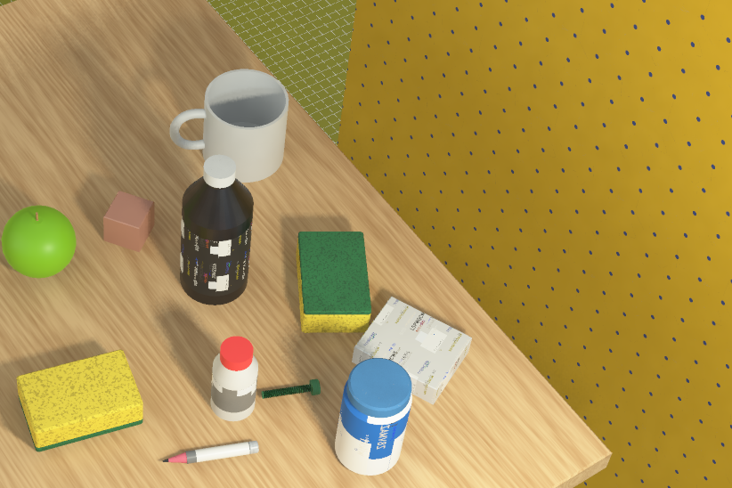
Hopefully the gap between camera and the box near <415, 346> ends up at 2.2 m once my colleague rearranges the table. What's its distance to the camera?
~1.59 m
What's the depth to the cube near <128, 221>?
~1.63 m
